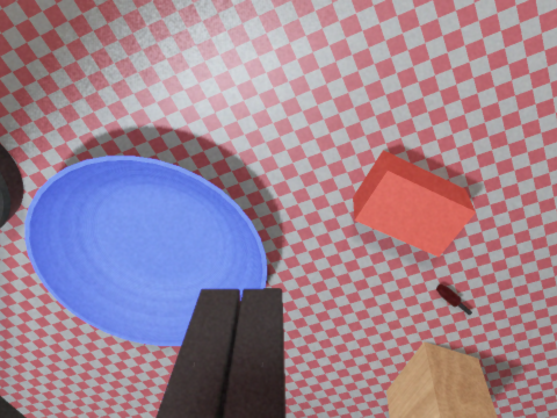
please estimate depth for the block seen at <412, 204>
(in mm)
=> 303 millimeters.
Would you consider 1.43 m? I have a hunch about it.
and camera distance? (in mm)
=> 303 millimeters.
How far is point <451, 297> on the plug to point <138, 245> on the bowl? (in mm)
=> 241 millimeters.
